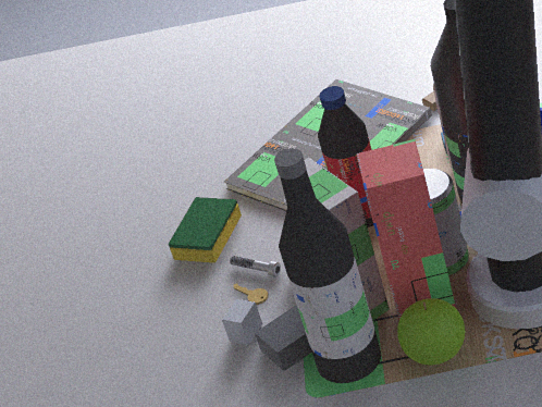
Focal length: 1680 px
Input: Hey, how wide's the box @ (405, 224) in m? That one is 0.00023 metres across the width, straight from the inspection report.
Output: 0.00023 metres can't be right. It looks like about 0.07 metres.
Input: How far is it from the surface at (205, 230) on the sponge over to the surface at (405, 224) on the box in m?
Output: 0.37 metres
